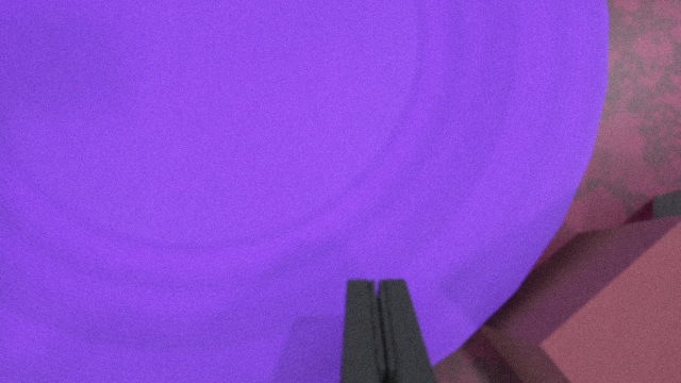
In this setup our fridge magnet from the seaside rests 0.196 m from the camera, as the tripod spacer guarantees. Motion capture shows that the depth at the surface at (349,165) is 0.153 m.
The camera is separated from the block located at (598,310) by 0.1 m.
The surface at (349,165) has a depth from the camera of 0.153 m.
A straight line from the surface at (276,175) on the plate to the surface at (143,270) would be 0.054 m long.
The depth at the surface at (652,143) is 0.159 m.
